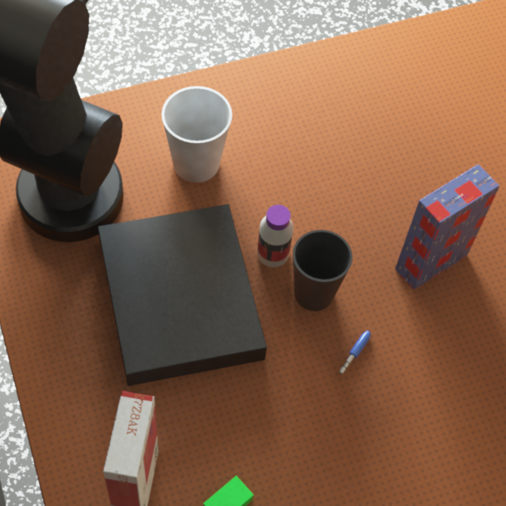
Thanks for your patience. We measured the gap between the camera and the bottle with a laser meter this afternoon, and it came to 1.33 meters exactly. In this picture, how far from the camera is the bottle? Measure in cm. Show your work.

Distance ≈ 133.0 cm, as given
No estimate is needed, so the answer is 133.0 cm.
